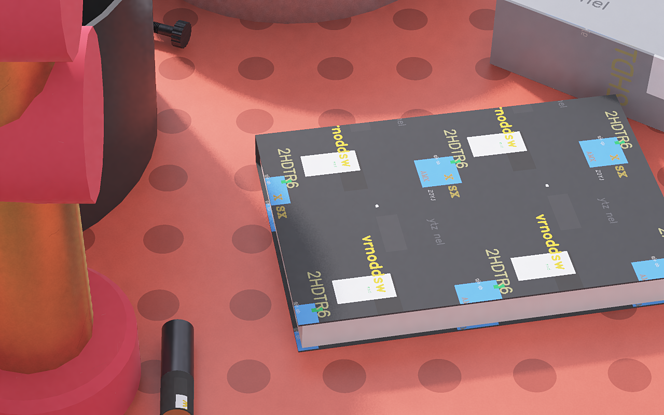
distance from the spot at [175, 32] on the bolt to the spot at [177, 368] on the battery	23.2cm
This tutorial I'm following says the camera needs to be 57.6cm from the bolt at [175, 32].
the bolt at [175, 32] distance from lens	86.6cm
